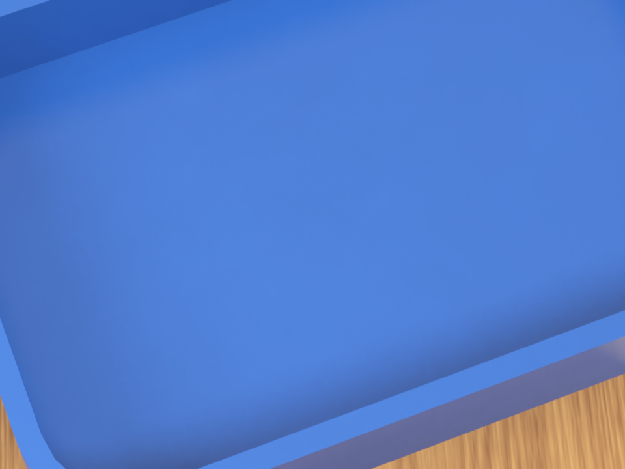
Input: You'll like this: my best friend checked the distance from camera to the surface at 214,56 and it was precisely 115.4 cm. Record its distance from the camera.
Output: 115.4 cm.
